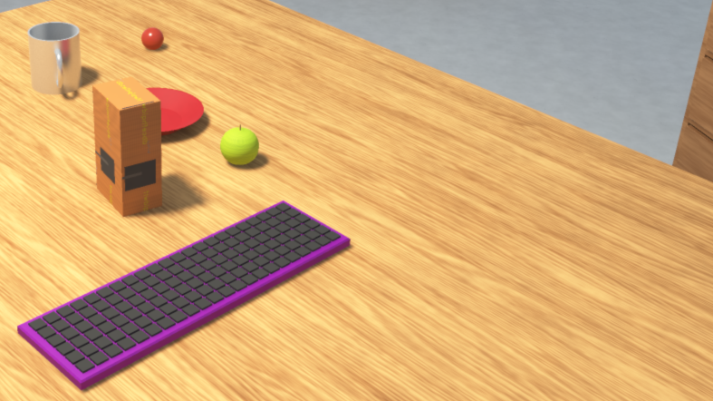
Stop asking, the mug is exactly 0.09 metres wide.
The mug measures 0.09 metres across.
